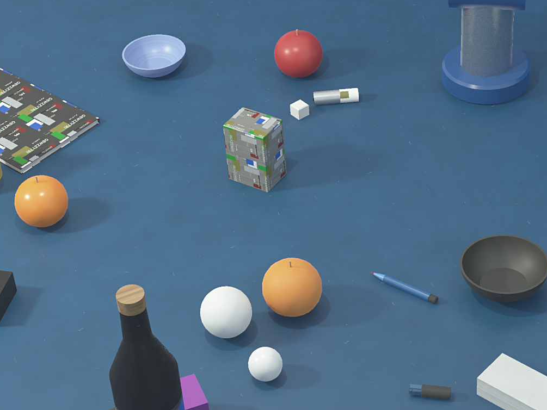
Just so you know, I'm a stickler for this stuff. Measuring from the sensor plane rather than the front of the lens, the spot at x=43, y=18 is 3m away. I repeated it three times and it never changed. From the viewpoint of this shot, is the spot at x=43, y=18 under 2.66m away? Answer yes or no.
No
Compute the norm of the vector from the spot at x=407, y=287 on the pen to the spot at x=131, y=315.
0.62m
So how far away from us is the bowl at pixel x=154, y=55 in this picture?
2.85m
